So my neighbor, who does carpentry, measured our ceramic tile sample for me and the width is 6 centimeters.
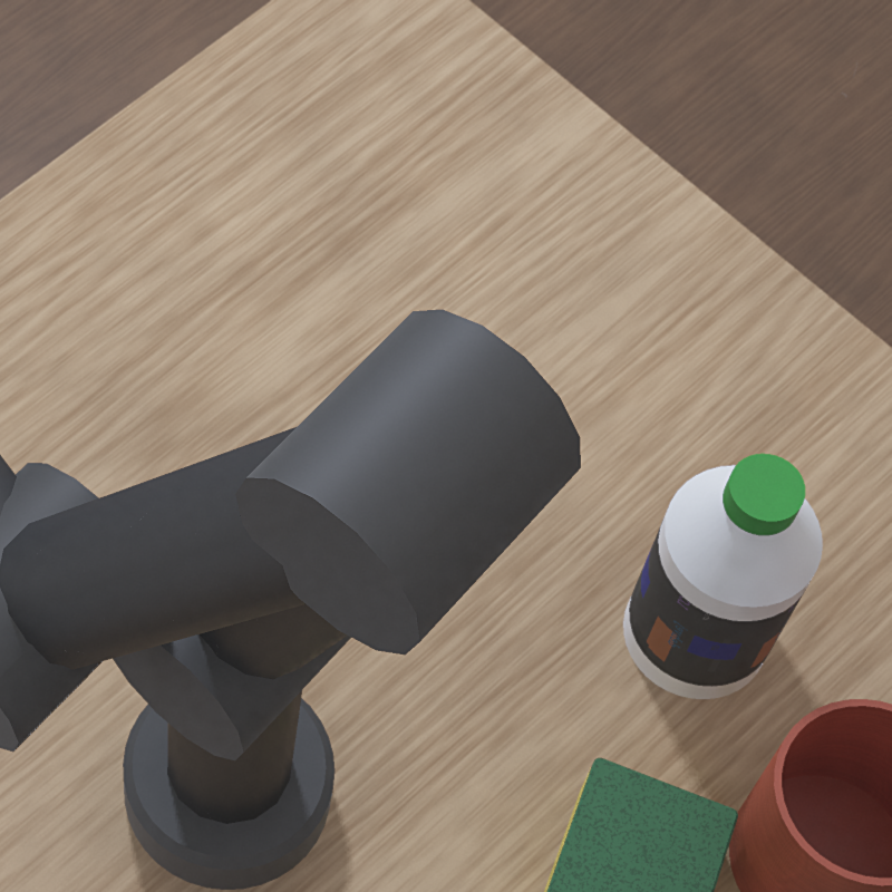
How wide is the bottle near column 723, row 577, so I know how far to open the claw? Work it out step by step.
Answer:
Distance from the camera ≈ 97.3 cm
Edges: (657, 536), (792, 612)
Size in pixels = sqrt((792 - 657)^2 + (612 - 536)^2) = 155 px
Focal length ≈ 2380 px
True size = distance from the camera * size in pixels / focal length = 97.3 * 155 / 2380 = 6.3 cm
